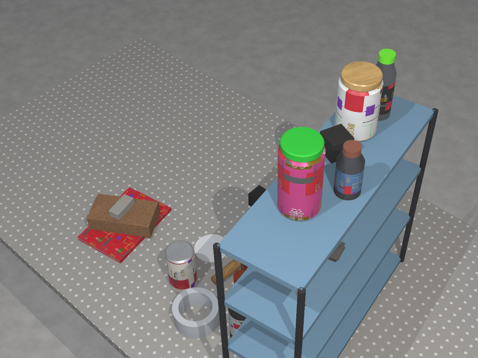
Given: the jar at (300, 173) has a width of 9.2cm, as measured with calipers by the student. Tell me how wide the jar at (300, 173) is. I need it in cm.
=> 9.2cm
